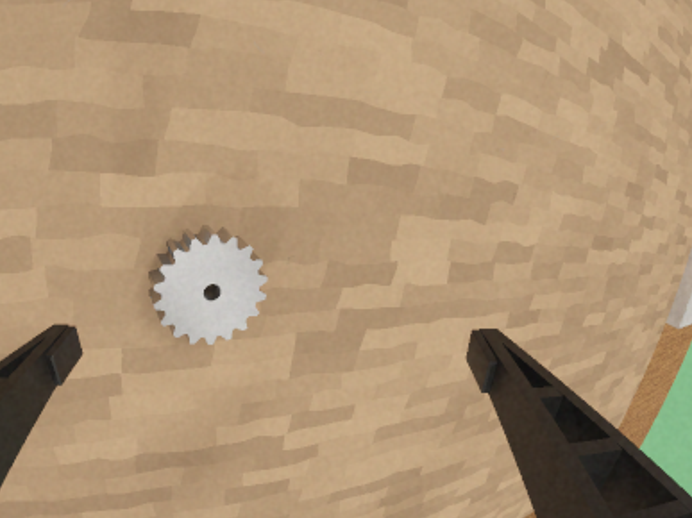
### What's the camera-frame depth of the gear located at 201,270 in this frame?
137 mm

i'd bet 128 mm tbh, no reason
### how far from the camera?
137 mm

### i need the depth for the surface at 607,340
343 mm

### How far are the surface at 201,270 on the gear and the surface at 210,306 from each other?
13 mm

